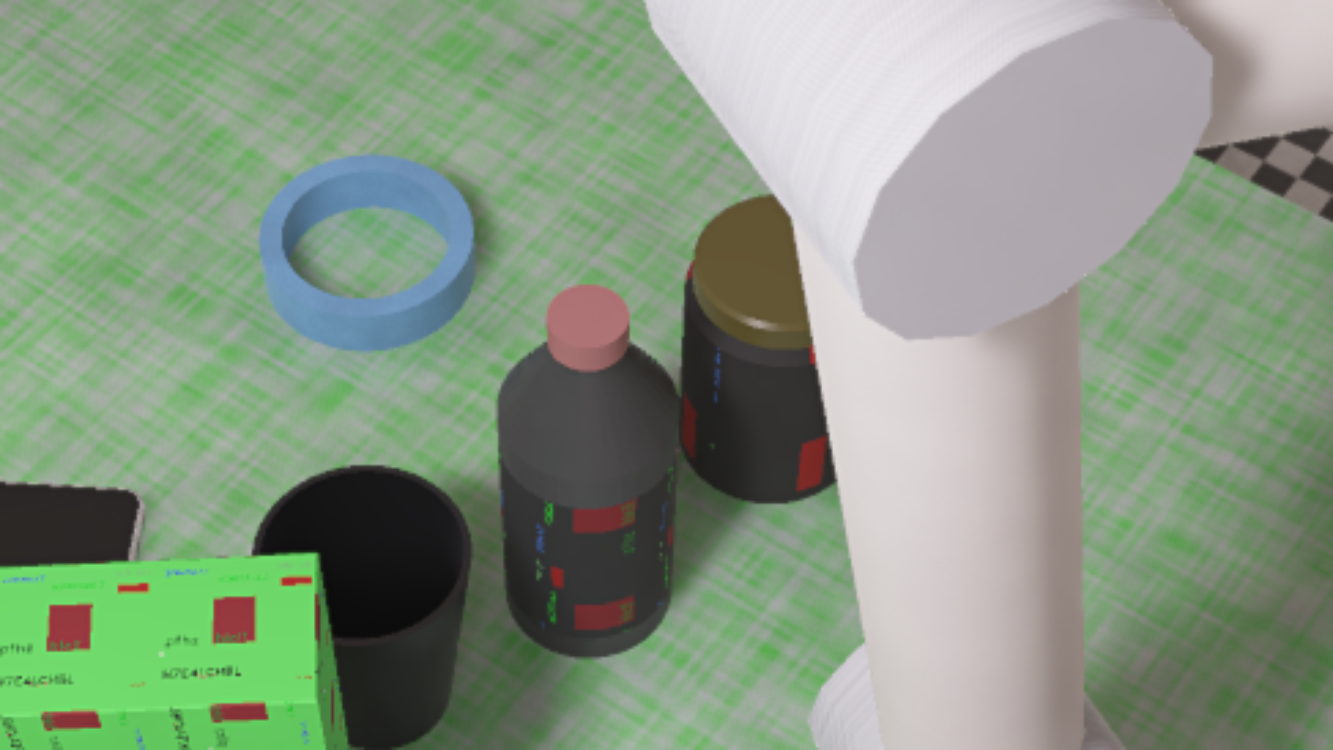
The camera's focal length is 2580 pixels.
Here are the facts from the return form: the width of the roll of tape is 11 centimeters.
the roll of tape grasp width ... 11 centimeters.
